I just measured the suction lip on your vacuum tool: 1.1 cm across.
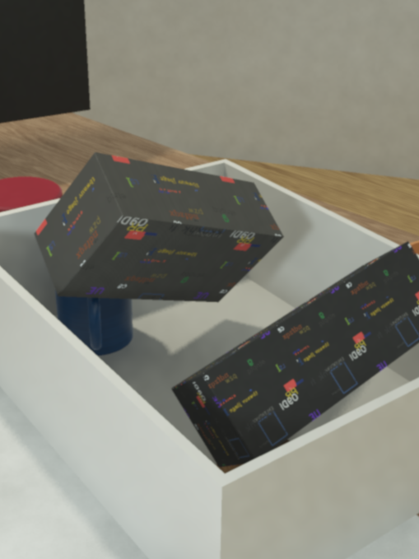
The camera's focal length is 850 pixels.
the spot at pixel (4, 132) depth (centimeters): 132
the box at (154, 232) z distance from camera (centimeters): 65
